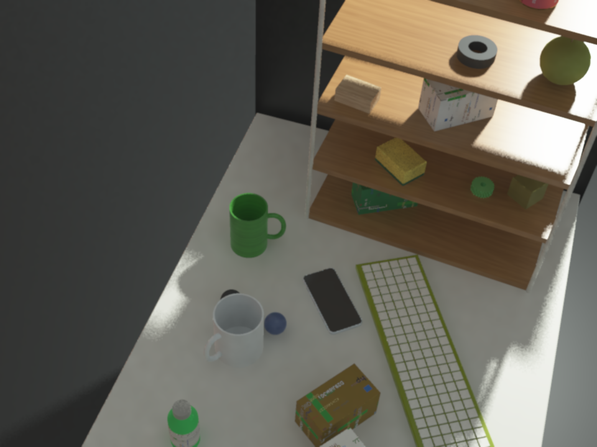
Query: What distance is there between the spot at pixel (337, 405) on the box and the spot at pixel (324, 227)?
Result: about 0.46 m
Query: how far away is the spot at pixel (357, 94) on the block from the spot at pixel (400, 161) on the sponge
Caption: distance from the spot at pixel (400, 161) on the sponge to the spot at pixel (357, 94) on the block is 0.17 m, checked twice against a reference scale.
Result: 0.17 m
